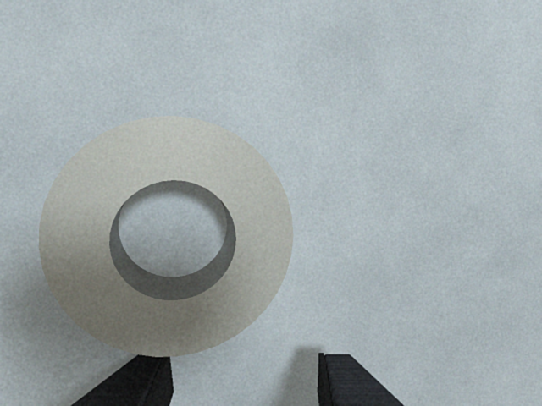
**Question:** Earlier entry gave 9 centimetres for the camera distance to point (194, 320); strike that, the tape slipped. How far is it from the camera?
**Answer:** 11.1 centimetres

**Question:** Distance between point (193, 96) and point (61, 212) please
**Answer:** 4.8 centimetres

